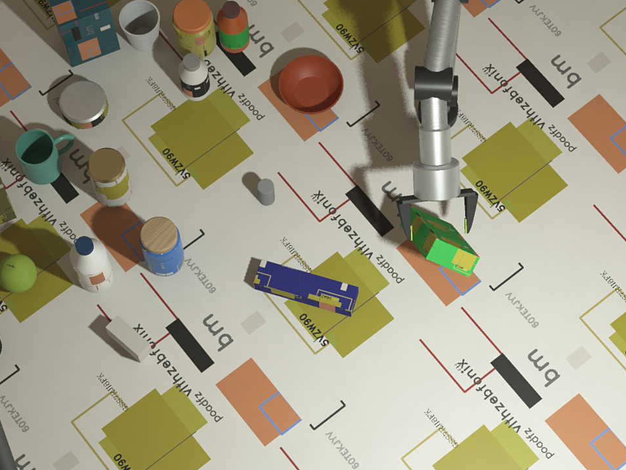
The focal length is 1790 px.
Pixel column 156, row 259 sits 305 centimeters from the camera.
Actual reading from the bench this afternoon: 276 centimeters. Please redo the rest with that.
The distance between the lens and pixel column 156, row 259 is 276 centimeters.
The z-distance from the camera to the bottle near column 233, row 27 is 289 centimeters.
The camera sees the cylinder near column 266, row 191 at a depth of 283 centimeters.
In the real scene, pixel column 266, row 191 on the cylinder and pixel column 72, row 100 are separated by 36 centimeters, point to point.
